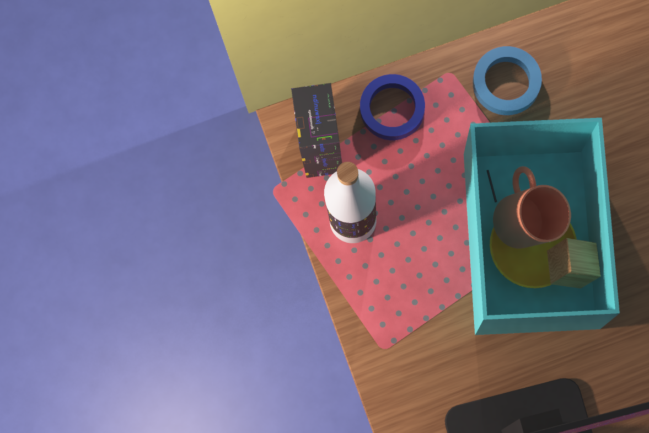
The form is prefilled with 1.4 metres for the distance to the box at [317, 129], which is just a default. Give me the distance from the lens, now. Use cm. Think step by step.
Physical size ≈ 6.0 cm
Edge pixels: (297, 133), (337, 127)
Apparent size = √((337 - 297)² + (133 - 127)²) = 40 px
Focal length ≈ 1230 px
Depth = focal length × physical size / apparent size = 1230 × 6.0 / 40 = 184.5 cm
